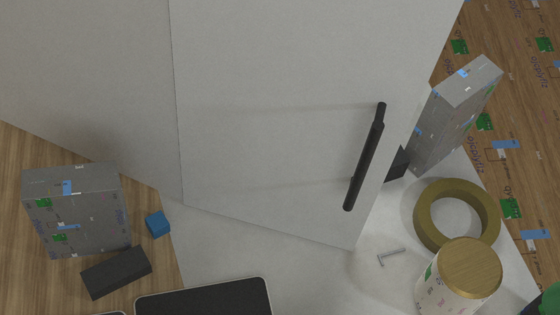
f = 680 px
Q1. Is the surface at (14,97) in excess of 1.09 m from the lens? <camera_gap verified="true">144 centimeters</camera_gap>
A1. yes

